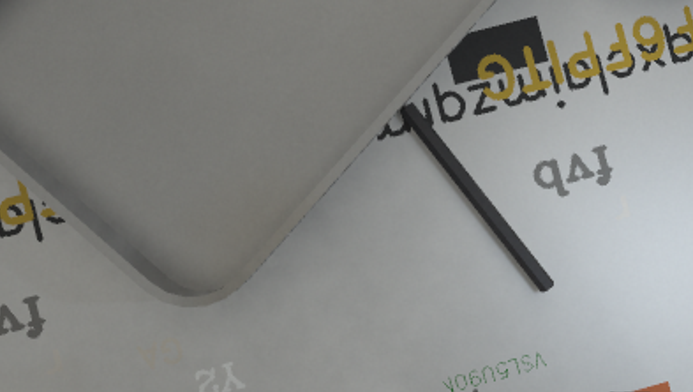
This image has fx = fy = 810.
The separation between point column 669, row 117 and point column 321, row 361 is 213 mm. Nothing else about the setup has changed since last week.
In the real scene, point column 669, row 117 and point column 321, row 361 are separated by 213 mm, point to point.
